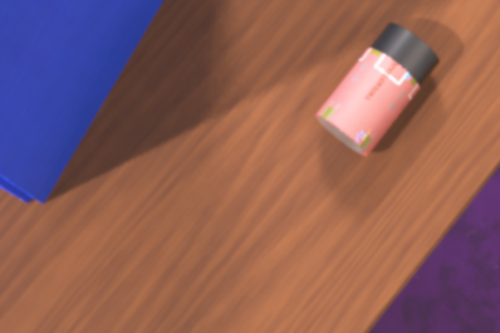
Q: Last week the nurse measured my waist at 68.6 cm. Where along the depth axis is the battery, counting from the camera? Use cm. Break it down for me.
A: Actual span ≈ 6.5 cm
Edges: (338, 139), (418, 37)
Span in pixels = √((418 - 338)² + (139 - 37)²) = 130 px
Focal length ≈ 1540 px
Depth = focal length × actual span / span in pixels = 1540 × 6.5 / 130 = 77.0 cm
